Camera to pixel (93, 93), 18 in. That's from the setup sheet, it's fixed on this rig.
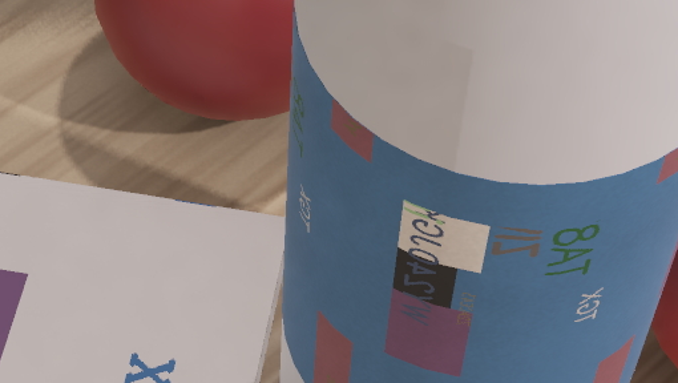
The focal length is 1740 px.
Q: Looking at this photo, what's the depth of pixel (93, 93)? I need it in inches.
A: 18 in.
